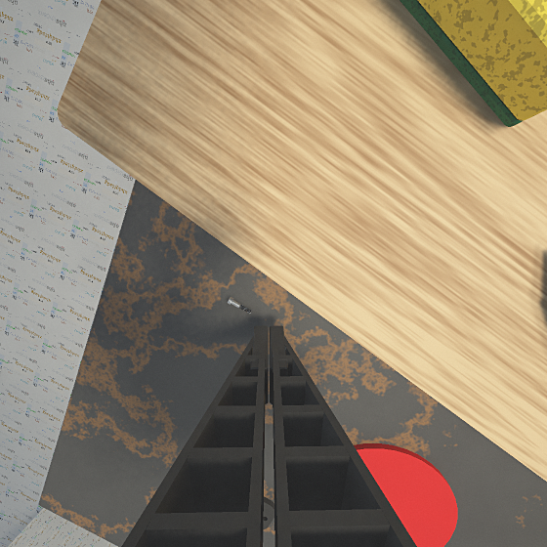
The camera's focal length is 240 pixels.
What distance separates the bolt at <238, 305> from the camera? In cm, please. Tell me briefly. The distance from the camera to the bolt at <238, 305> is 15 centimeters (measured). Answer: That's 15 centimetres.
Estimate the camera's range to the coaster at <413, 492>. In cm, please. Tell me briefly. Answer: It's 15.9 centimetres away.
